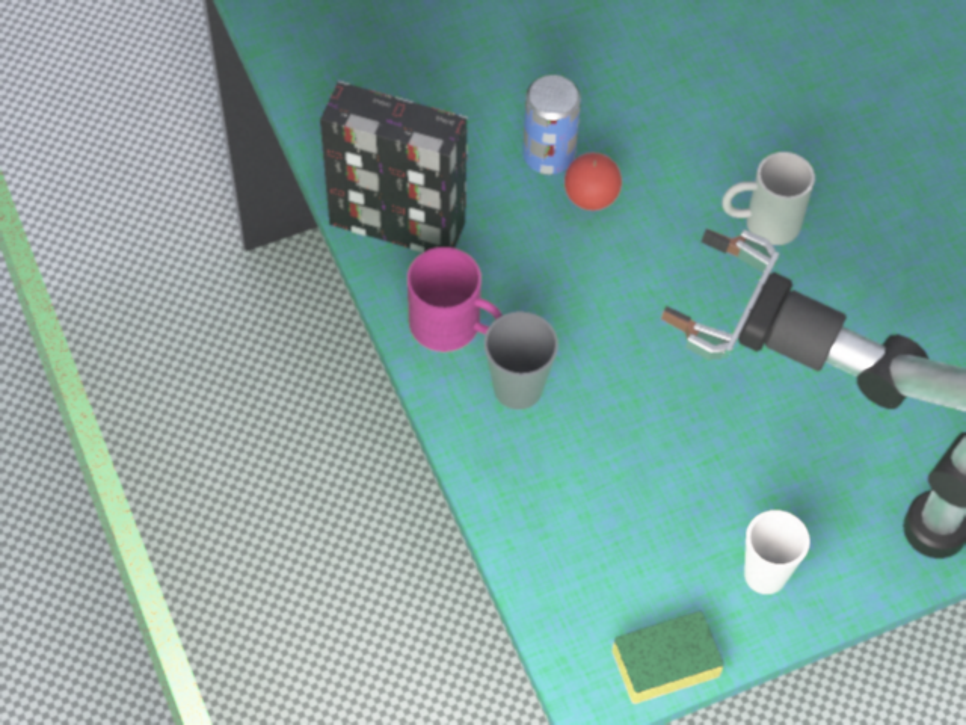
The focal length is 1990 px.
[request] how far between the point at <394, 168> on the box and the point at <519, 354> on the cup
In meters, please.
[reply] 0.26 m
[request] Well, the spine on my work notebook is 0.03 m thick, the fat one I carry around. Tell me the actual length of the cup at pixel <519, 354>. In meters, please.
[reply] 0.11 m
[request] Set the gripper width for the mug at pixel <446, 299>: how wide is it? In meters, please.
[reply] 0.09 m
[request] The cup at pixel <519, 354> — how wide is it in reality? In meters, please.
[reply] 0.08 m
